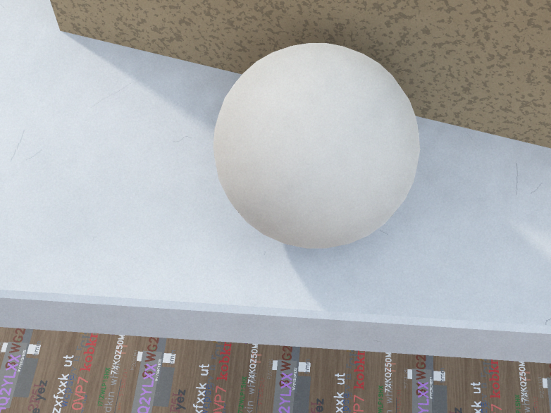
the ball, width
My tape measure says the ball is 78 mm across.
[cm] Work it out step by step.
Real size = 7.8 cm (as stated)
No estimate is needed, so the answer is 7.8 cm.
